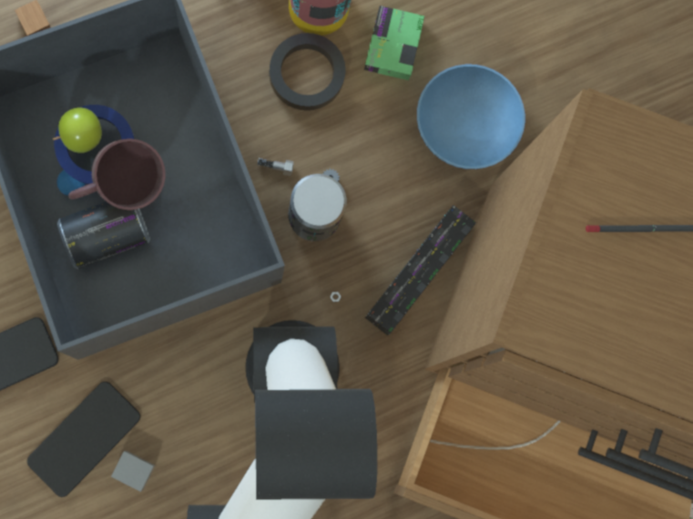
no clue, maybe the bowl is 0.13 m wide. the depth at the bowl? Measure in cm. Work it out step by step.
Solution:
Actual span ≈ 14.9 cm
Edge pixels: (417, 117), (524, 117)
Apparent span = 524 − 417 = 107 px
Focal length ≈ 1170 px
Depth = focal length × actual span ÷ apparent span = 1170 × 14.9 ÷ 107 = 162.9 cm
